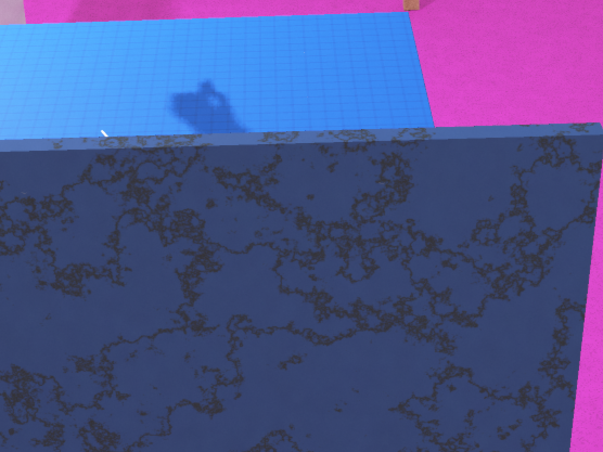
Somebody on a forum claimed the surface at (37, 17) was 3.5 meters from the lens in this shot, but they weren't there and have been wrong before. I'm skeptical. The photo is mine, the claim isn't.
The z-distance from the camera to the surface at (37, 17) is 4.9 meters.
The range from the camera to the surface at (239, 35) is 2.5 meters.
